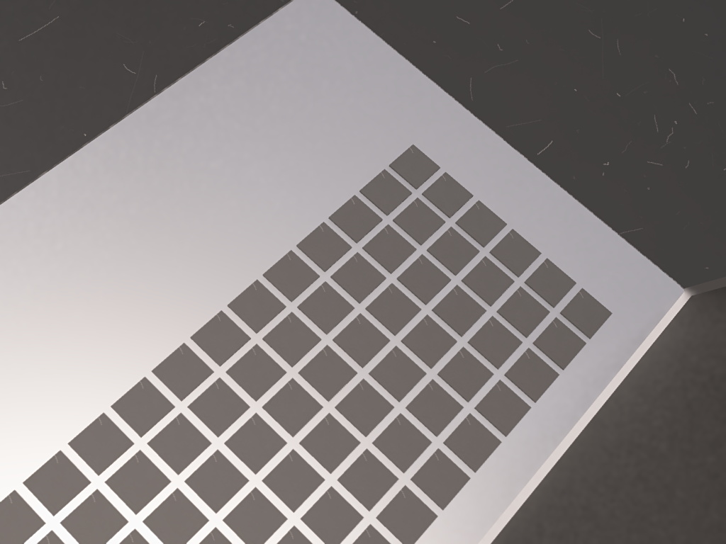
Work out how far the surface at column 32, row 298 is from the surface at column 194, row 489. 0.095 meters
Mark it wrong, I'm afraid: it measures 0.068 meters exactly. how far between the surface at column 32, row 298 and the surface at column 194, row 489 0.068 meters
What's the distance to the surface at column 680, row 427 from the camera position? 0.199 meters
